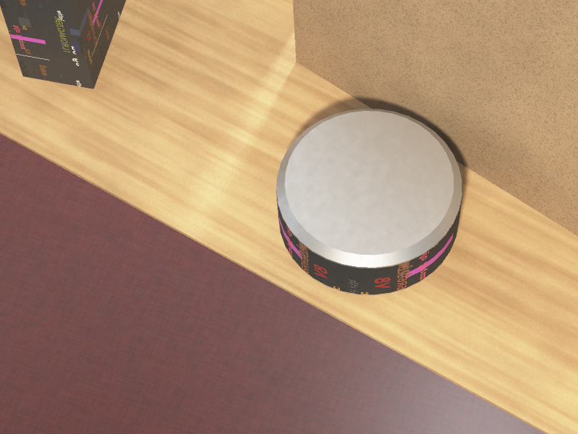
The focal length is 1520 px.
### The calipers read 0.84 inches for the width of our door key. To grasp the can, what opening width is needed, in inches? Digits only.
3.3

